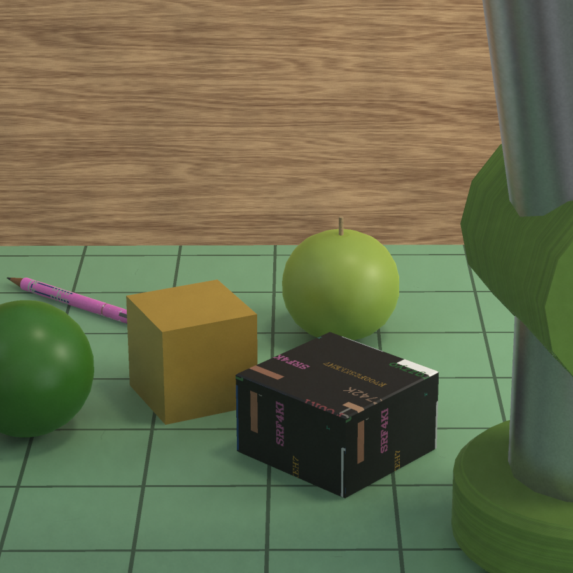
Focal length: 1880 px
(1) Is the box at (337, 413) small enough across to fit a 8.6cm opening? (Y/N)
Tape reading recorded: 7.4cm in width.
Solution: Y
